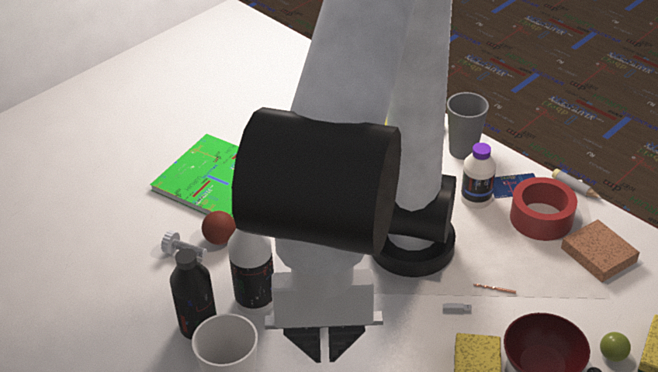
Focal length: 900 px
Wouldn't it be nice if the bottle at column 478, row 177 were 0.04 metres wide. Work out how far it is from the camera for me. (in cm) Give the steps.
Real span ≈ 5.4 cm
Edges: (462, 173), (495, 177)
Span in the image = √((495 − 462)² + (177 − 173)²) = 33 px
Depth = focal length × real span ÷ span in the image = 900 × 5.4 ÷ 33 = 147.3 cm
